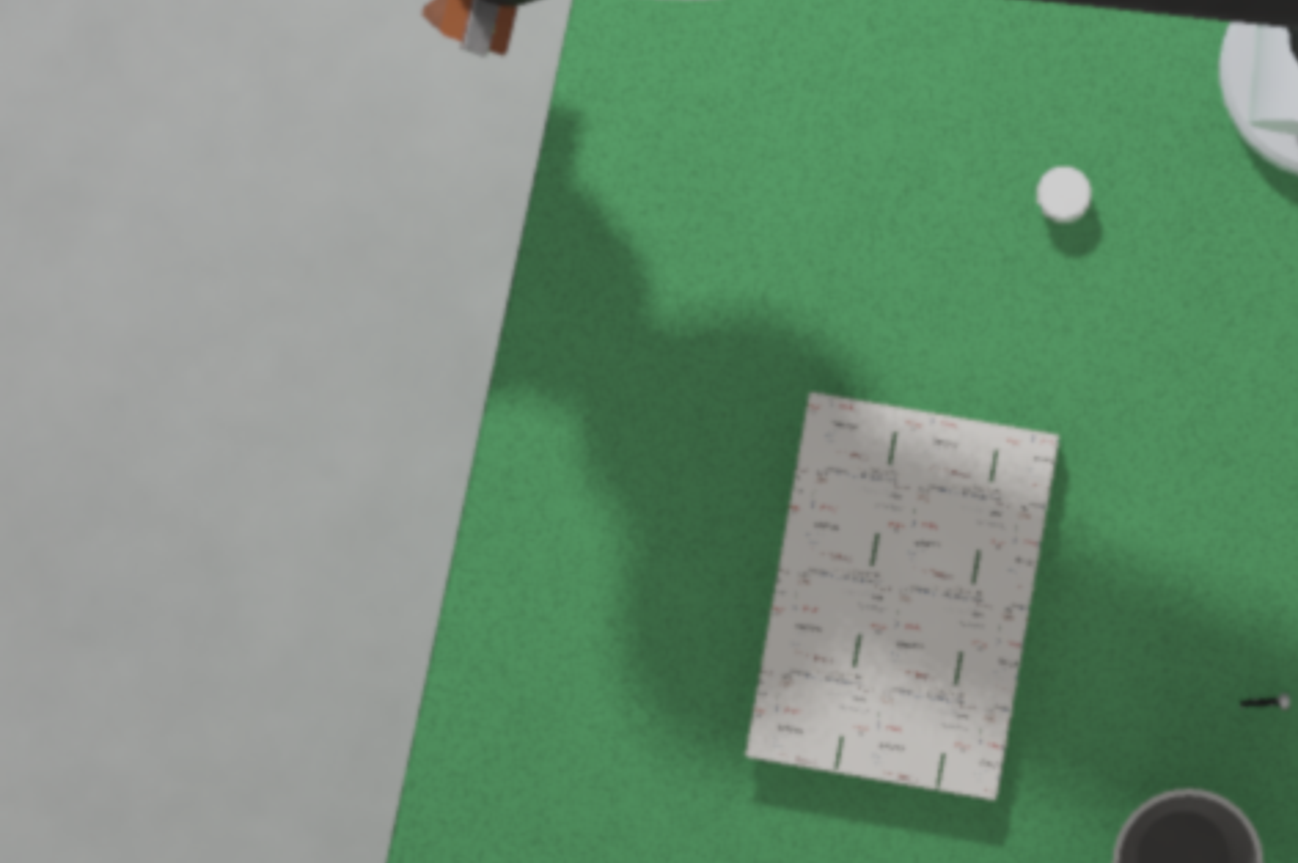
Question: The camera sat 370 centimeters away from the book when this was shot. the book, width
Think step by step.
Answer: Depth ≈ 370.0 cm, as given
Endpoints: (780, 574), (1027, 617)
Size in the image = √((1027 - 780)² + (617 - 574)²) = 251 px
Focal length ≈ 5530 px
Actual size = depth × size in the image / focal length = 370.0 × 251 / 5530 = 16.8 cm
